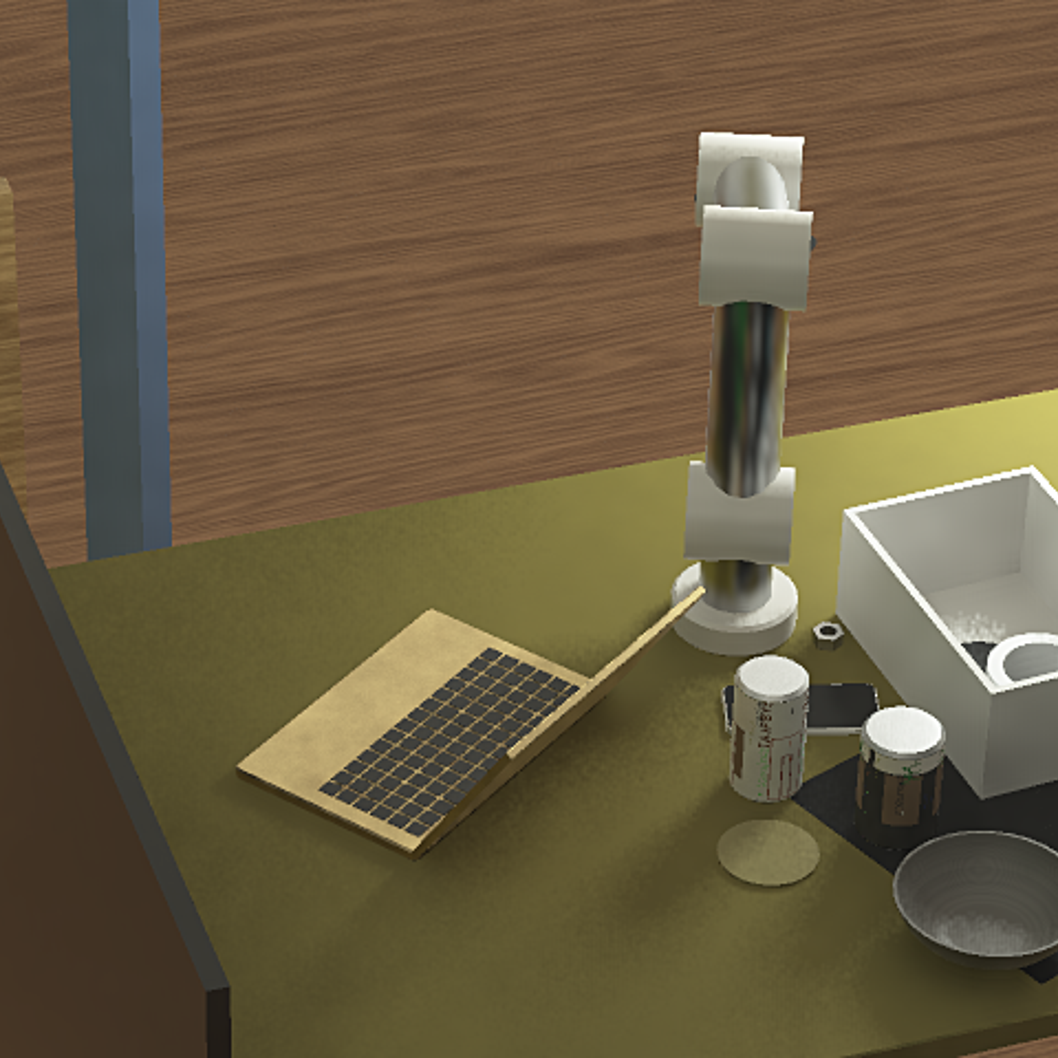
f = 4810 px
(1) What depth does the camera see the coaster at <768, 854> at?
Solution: 4.25 meters
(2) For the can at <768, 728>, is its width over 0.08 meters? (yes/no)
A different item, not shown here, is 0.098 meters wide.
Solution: No
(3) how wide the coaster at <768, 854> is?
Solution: 0.09 meters
